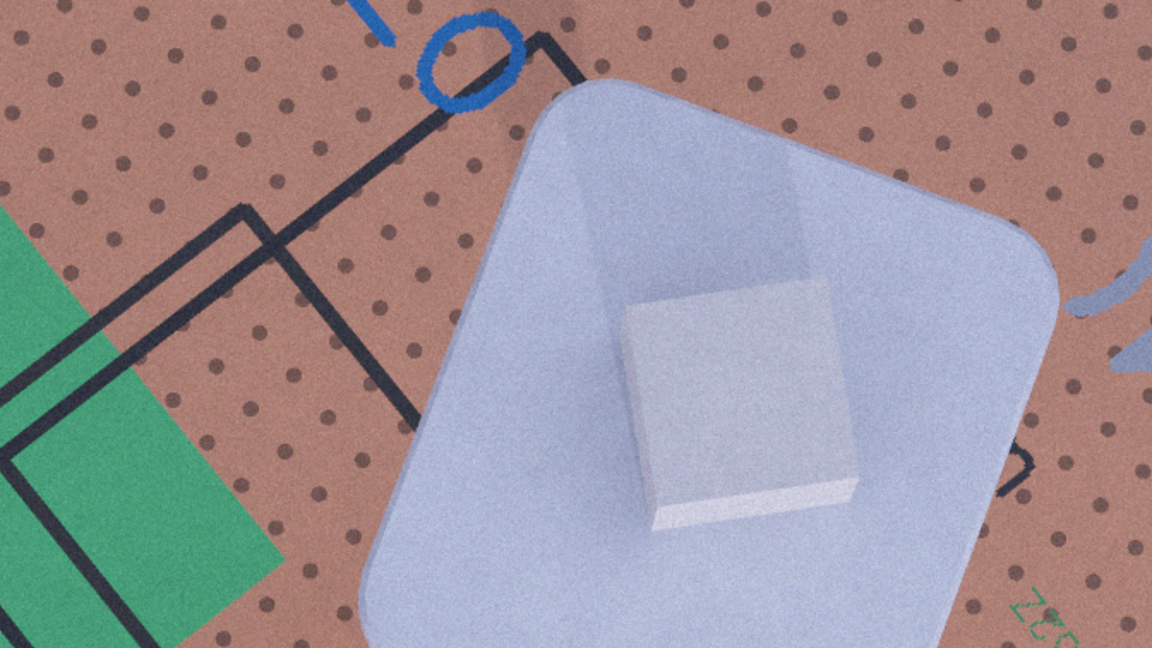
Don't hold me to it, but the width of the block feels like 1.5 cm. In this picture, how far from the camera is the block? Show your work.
Physical size ≈ 3.0 cm
Endpoints: (633, 420), (844, 386)
Apparent size = sqrt((844 - 633)^2 + (420 - 386)^2) = 214 px
Focal length ≈ 6920 px
Depth = focal length * physical size / apparent size = 6920 * 3.0 / 214 = 97.0 cm
